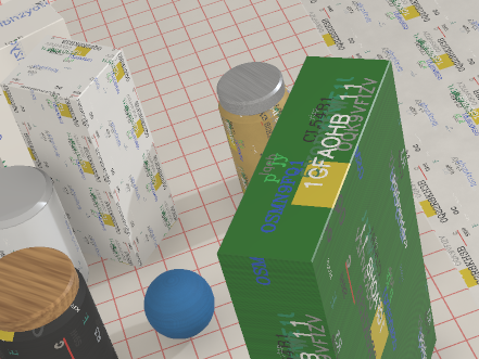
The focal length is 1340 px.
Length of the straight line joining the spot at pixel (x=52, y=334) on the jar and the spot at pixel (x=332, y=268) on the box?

about 298mm

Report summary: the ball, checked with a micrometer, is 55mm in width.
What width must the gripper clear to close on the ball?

55mm

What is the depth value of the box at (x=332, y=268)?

about 776mm

